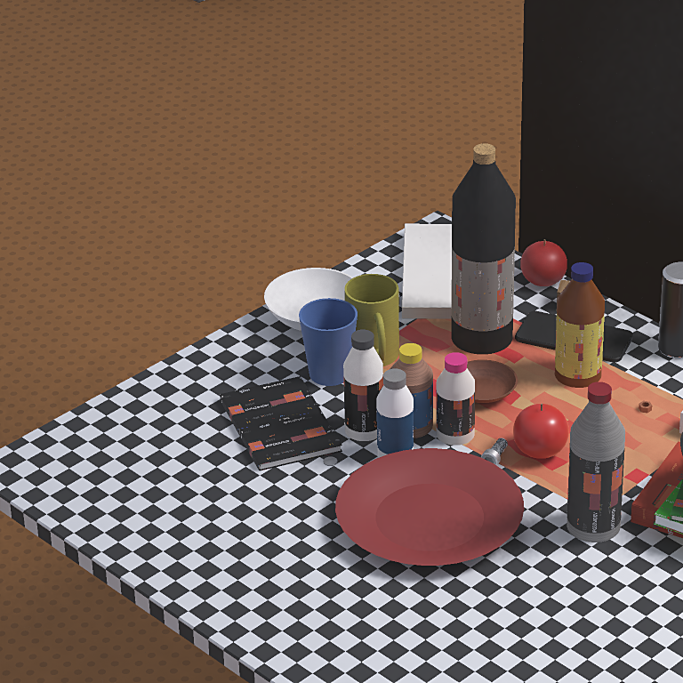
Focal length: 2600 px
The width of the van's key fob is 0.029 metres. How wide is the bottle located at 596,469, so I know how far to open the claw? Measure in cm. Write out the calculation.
Depth ≈ 327.8 cm
Endpoints: (569, 460), (624, 463)
Size in pixels = sqrt((624 - 569)^2 + (463 - 460)^2) = 55 px
Physical size = depth * size in pixels / focal length = 327.8 * 55 / 2600 = 6.9 cm
